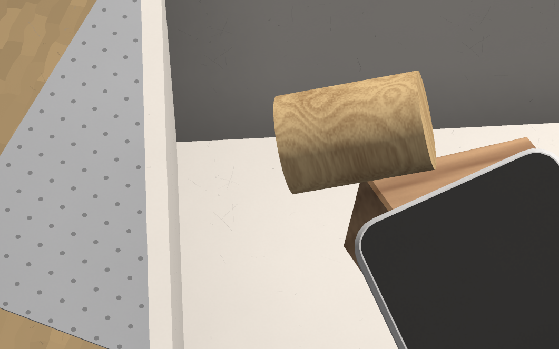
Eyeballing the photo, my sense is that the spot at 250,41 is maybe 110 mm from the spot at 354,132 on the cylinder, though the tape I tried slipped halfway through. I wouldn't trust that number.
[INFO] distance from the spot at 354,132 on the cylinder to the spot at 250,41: 95 mm
